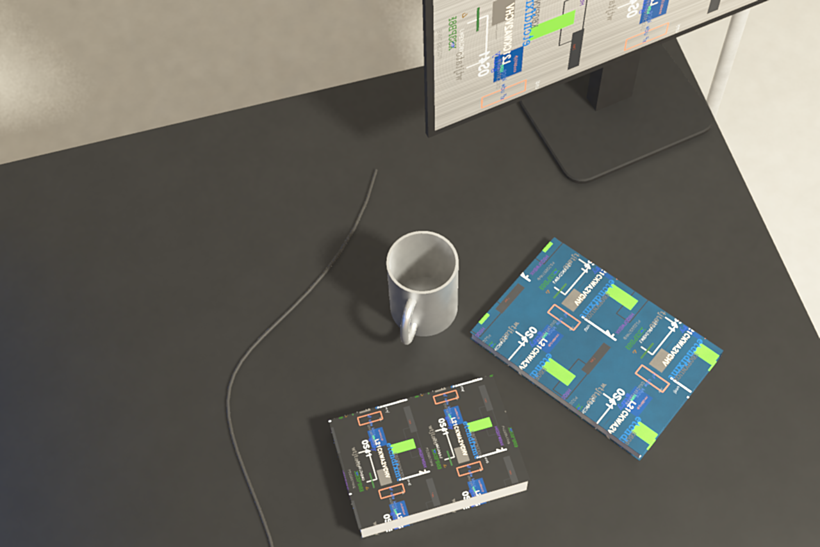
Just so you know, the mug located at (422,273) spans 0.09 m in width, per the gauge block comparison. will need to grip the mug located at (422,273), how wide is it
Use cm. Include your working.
Physical span: about 9.0 cm (from the question)
No estimate is needed, so the answer is 9.0 cm.
